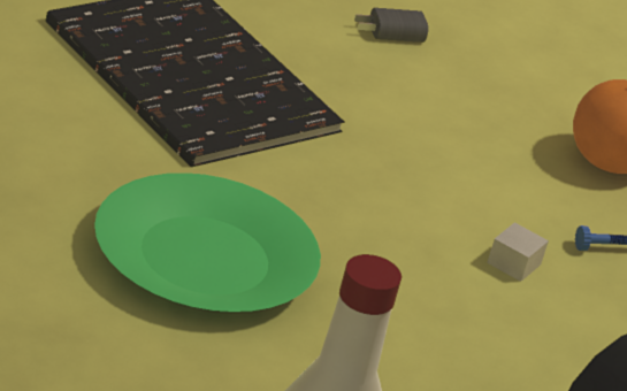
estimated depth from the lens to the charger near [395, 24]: 2.12 metres
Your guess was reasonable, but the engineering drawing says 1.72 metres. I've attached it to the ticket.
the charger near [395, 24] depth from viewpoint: 1.72 metres
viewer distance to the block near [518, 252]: 1.52 metres
